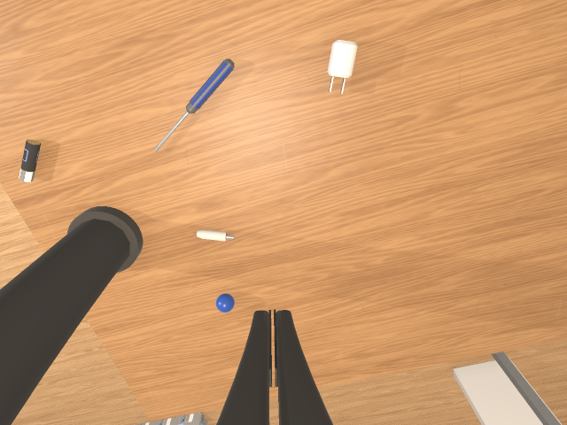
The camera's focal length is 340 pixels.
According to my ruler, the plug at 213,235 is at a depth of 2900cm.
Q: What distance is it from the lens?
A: Roughly 43.8cm. The 2900cm figure must have the wrong number or unit.
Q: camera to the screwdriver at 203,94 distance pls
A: around 37cm
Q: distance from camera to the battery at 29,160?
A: around 39.4cm
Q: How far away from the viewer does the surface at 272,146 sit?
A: around 40.6cm
